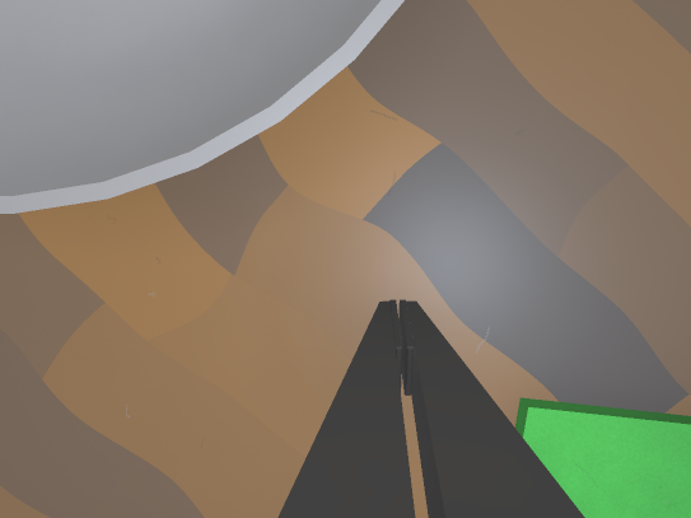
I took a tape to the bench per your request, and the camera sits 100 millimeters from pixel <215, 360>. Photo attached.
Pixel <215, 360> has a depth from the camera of 100 millimeters.
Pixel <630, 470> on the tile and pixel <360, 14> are 107 millimeters apart.
